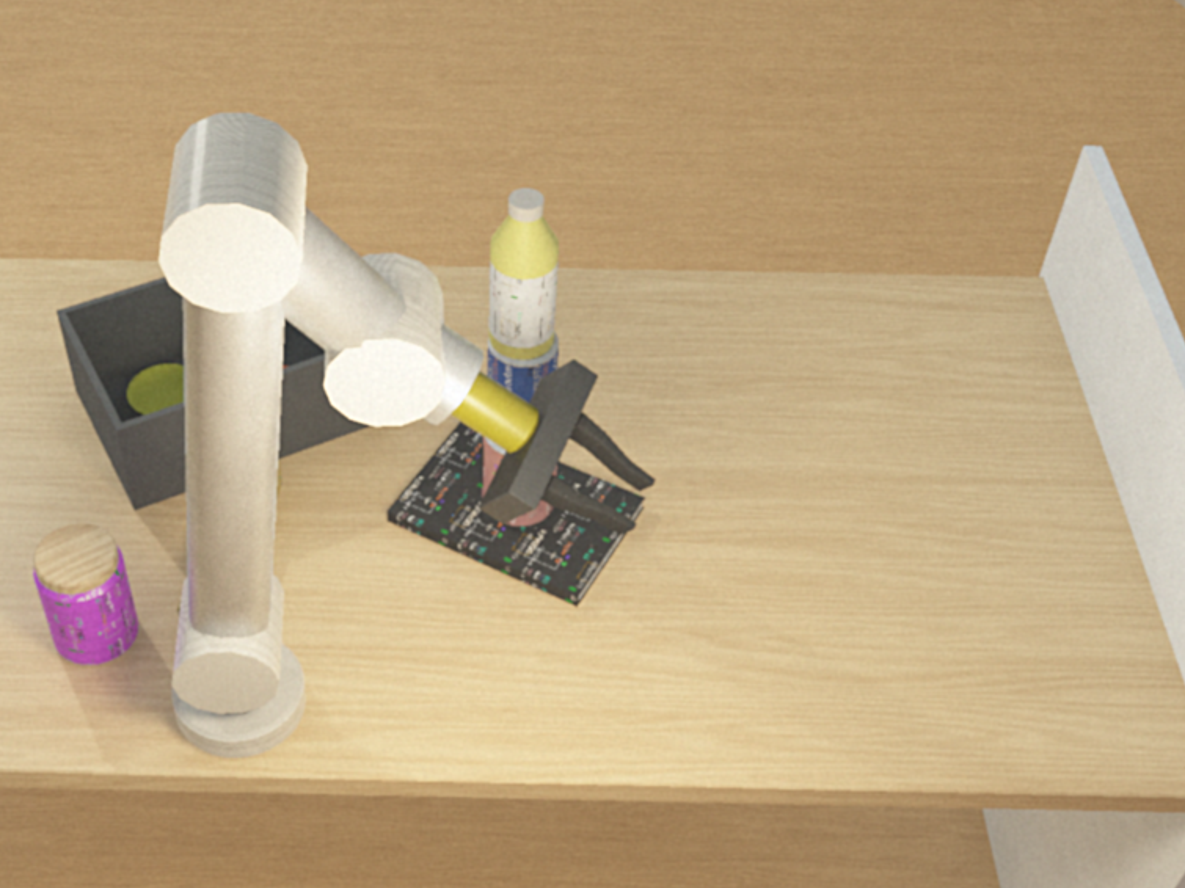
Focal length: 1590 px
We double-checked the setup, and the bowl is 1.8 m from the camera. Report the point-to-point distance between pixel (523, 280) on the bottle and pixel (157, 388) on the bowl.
About 0.57 m.
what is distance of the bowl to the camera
1.8 m.
